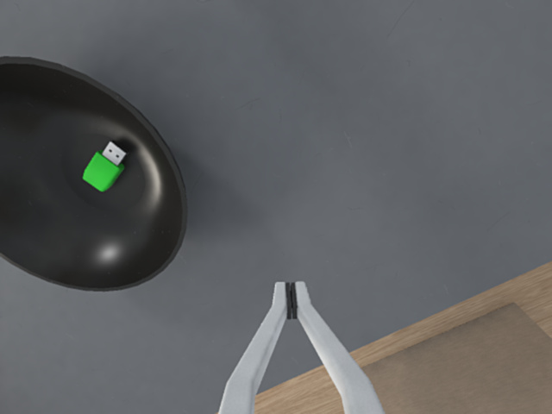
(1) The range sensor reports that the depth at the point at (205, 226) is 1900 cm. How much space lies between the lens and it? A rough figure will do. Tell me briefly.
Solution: 1900 cm can't be right. It looks like about 22 cm.
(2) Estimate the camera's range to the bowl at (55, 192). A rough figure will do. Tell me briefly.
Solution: Maybe 20 cm.
